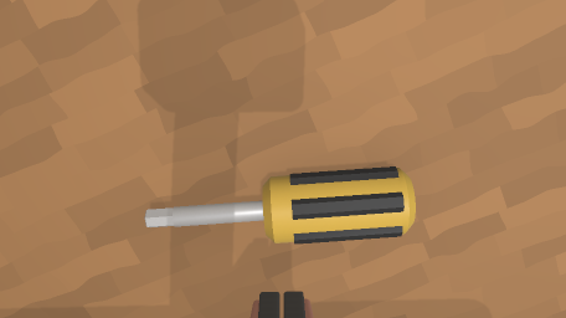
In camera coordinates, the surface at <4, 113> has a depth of 170 mm.
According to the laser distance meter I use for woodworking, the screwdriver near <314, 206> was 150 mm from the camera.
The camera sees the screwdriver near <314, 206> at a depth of 150 mm.
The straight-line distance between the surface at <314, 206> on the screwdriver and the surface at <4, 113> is 113 mm.
